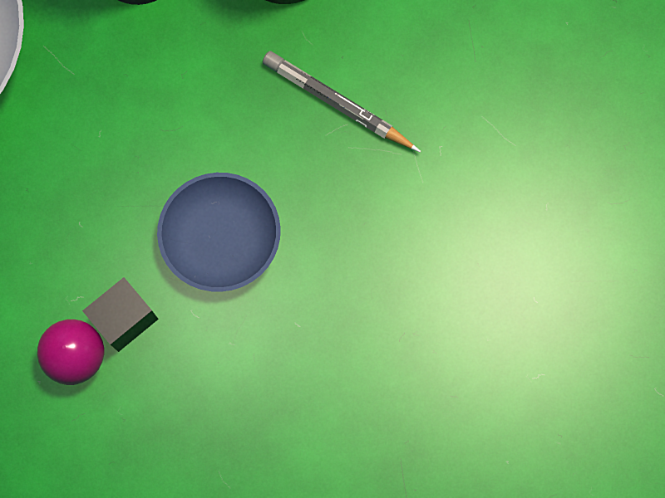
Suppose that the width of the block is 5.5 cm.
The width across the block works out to 5.5 cm.
